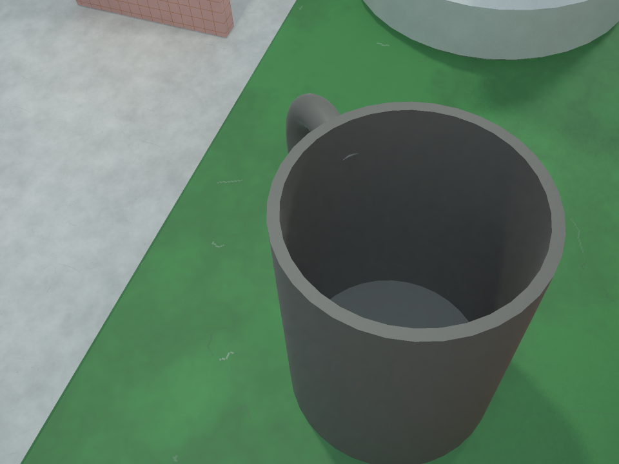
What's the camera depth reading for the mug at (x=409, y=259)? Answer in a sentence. It's roughly 0.232 m from the lens.
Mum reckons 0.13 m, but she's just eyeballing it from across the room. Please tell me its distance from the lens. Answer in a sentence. The mug at (x=409, y=259) sits about 0.232 m away.
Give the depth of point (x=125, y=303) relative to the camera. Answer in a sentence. That's 0.249 m.
